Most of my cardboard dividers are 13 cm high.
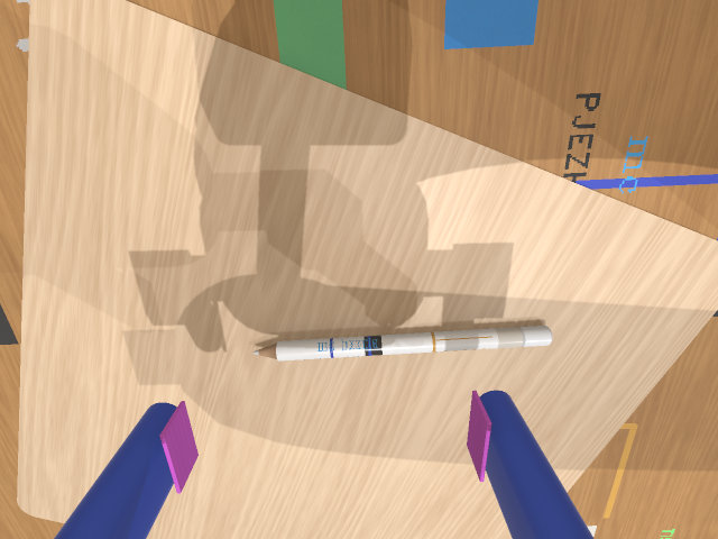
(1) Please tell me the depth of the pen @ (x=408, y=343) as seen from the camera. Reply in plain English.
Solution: Roughly 14.9 cm from the viewpoint.
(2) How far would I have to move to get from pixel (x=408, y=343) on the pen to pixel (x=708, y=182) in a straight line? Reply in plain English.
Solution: Estimated: 12.7 cm.
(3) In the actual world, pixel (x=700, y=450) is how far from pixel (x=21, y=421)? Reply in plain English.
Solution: It comes to 33.7 cm.
